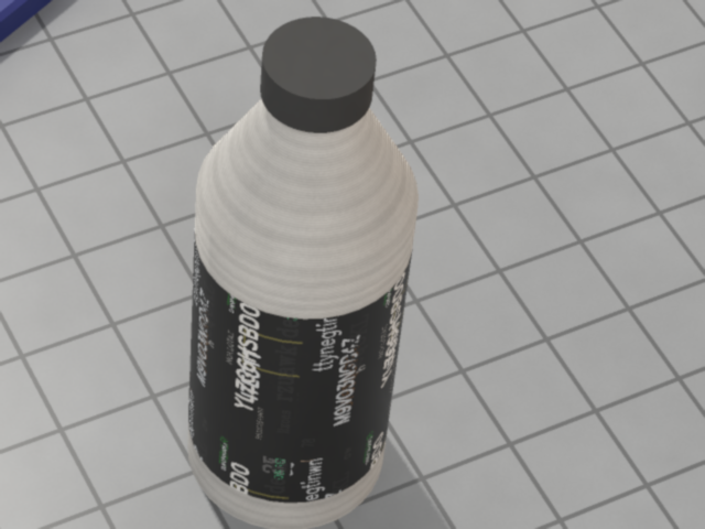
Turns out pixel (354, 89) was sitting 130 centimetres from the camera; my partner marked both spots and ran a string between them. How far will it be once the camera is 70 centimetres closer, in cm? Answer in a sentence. That would be 60 centimetres.
